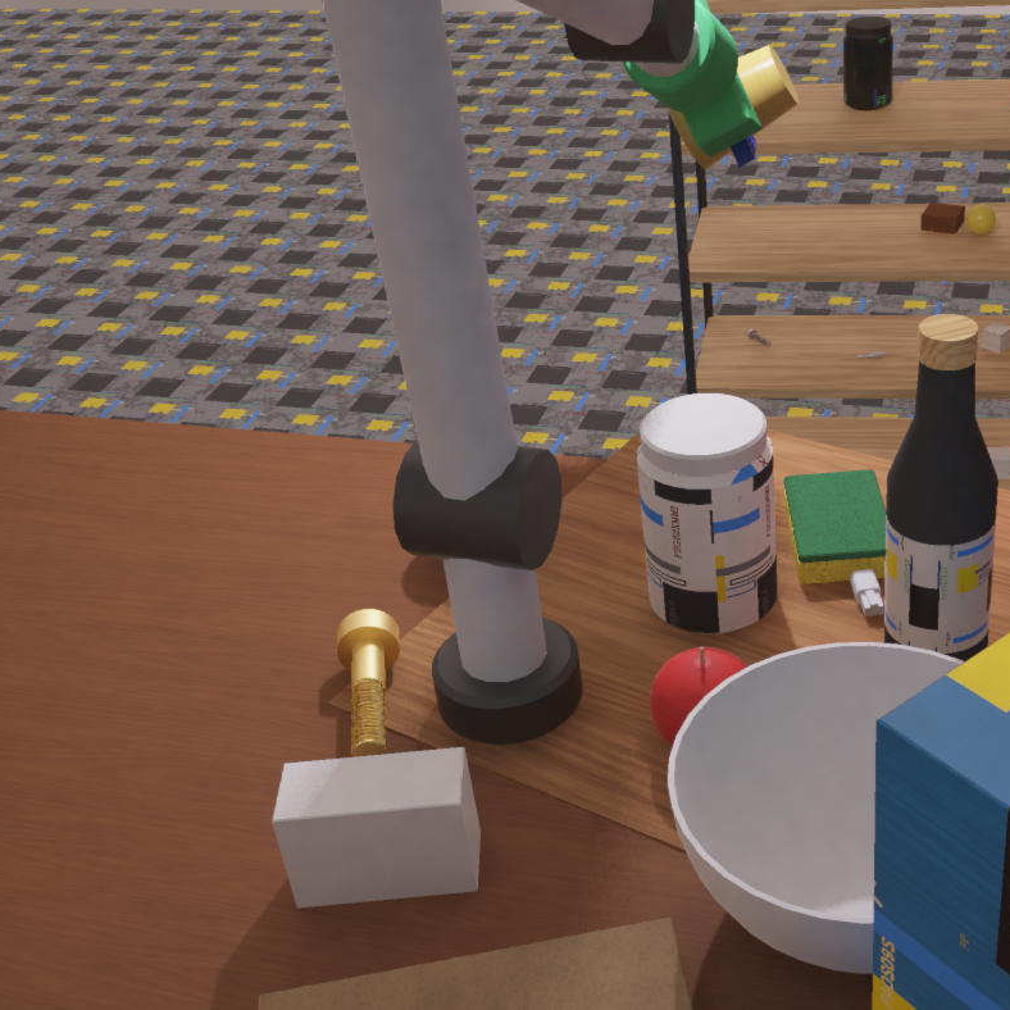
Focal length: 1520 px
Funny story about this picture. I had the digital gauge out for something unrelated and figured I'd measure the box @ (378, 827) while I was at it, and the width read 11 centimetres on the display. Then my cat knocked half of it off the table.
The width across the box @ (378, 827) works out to 11 centimetres.
